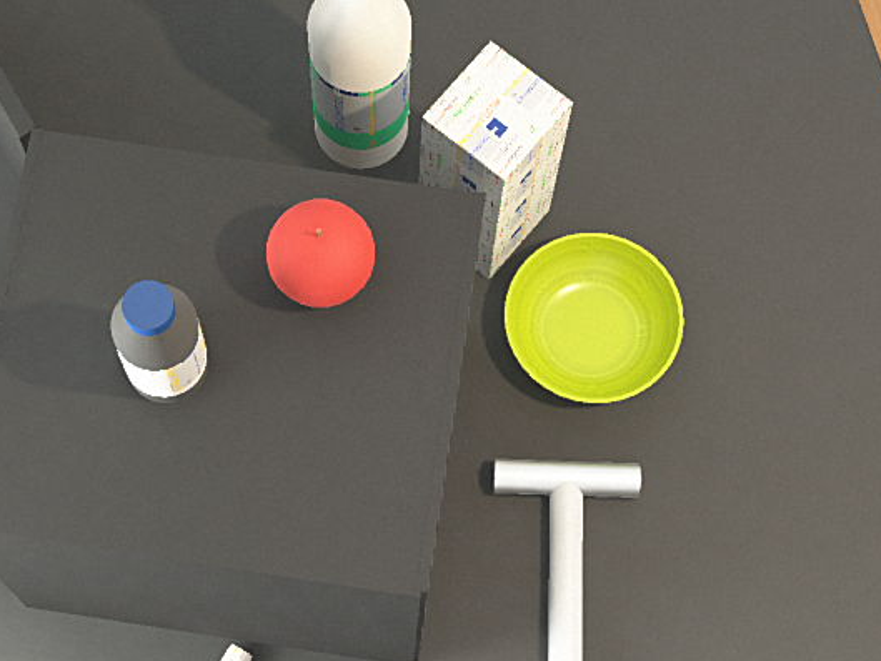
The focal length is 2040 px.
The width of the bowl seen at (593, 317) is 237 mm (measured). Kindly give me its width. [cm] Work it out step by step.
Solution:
Actual size = 23.7 cm (from the question)
No estimate is needed, so the answer is 23.7 cm.
